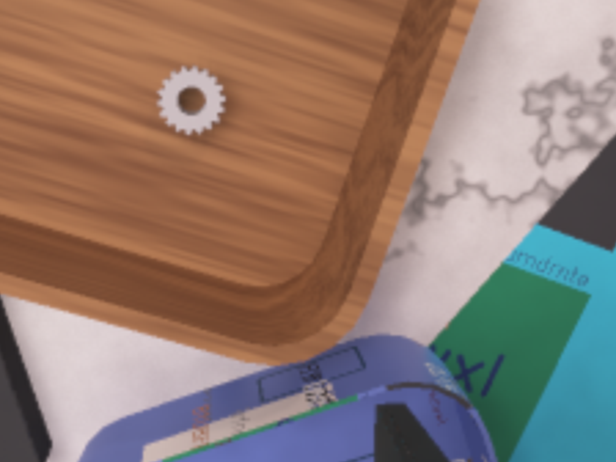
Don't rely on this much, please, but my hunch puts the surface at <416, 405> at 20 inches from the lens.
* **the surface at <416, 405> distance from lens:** 13.9 inches.
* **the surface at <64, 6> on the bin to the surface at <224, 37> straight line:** 2.5 inches.
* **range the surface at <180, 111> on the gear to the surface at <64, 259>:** 2.8 inches.
